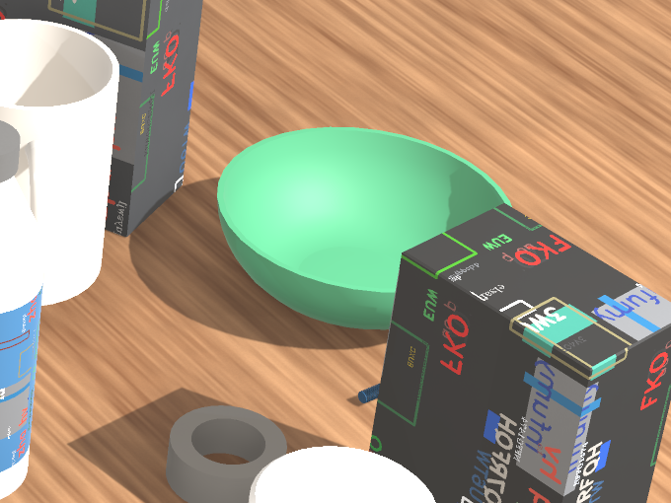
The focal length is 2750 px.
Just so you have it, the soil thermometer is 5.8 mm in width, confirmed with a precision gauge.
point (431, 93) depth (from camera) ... 1483 mm
